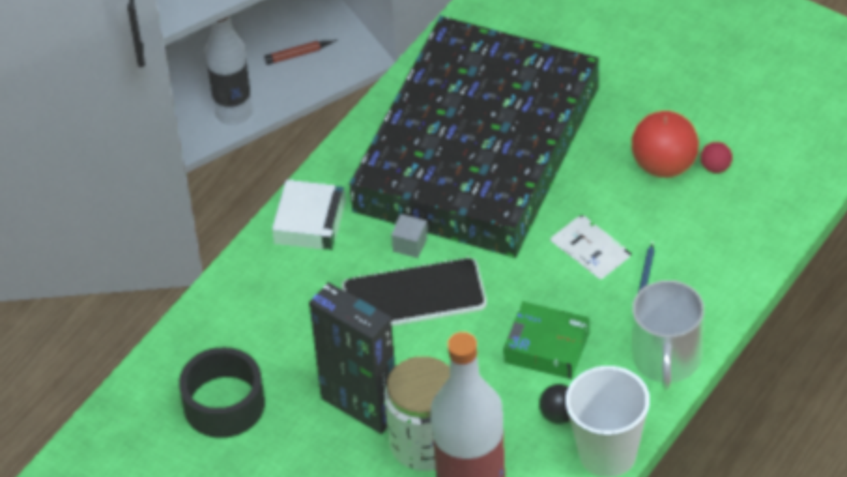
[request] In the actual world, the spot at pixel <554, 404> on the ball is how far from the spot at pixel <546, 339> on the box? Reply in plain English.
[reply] Roughly 10 cm.
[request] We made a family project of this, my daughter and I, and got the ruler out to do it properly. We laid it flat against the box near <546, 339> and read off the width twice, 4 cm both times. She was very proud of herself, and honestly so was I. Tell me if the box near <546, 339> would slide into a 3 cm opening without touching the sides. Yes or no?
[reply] no
